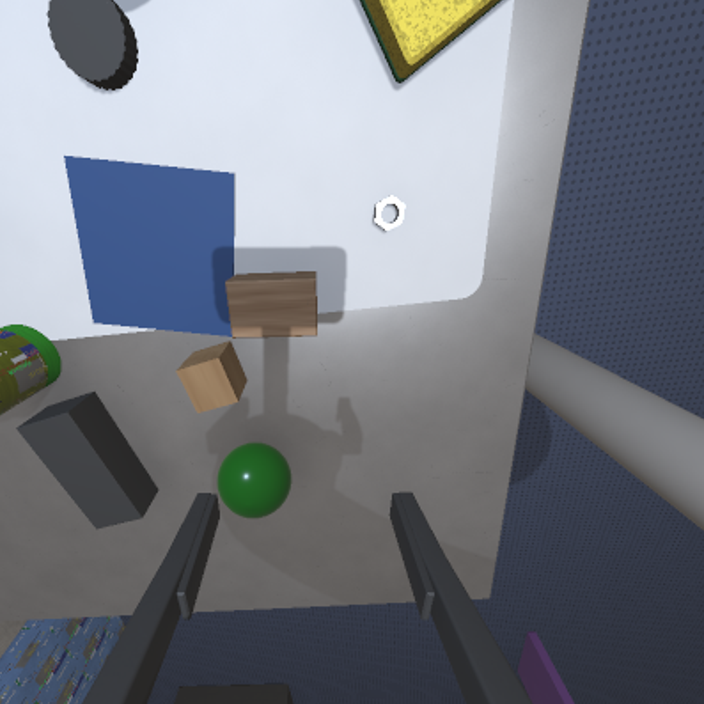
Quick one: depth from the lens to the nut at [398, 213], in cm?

22.3 centimeters.

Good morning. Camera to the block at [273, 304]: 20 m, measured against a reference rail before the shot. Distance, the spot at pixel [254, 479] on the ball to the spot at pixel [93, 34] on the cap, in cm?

25.3 centimeters.

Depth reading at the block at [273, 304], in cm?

About 20.1 centimeters, going by the photo. Is 20 m a typo?

